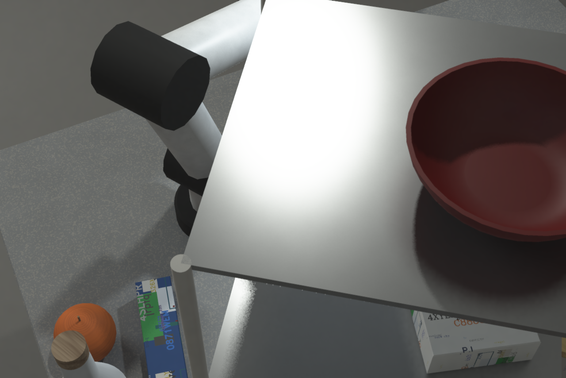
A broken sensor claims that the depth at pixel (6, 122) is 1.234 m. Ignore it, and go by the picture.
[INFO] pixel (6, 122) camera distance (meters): 2.251
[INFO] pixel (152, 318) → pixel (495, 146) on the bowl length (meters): 0.626
